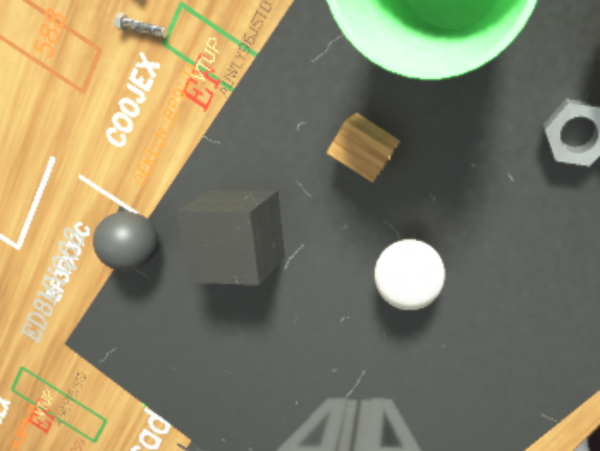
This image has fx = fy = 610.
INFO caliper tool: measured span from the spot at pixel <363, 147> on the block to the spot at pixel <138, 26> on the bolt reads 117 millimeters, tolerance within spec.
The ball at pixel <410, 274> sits 259 millimeters from the camera.
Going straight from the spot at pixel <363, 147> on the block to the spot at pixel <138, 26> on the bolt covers 117 millimeters.
